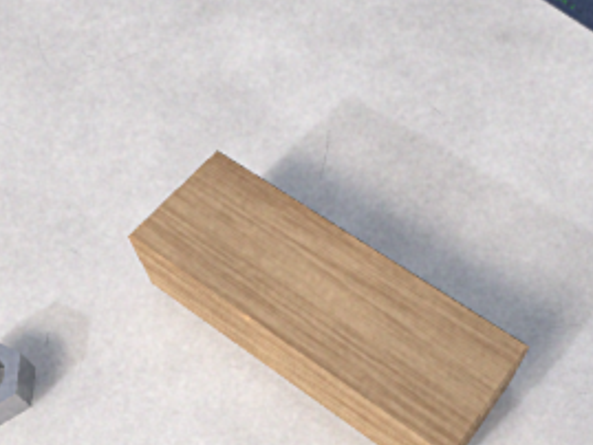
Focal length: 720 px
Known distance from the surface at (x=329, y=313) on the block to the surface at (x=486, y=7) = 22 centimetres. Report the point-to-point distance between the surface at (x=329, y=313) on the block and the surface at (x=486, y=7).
22 centimetres
